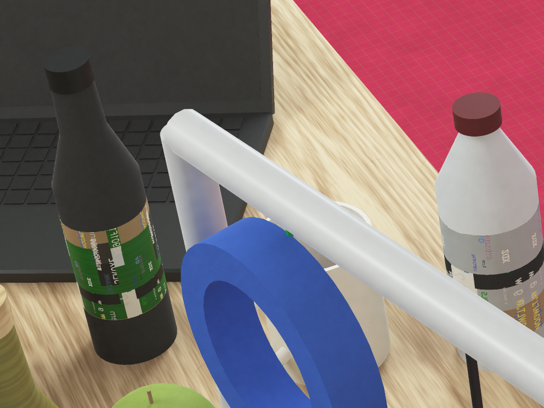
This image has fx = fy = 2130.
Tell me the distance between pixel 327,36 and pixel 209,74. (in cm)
147.3 centimetres
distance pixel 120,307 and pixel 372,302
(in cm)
17.4 centimetres
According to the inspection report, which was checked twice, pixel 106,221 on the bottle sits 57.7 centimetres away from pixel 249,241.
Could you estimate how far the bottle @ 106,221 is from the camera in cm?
140.5 centimetres
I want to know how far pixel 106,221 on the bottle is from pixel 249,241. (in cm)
57.7 centimetres
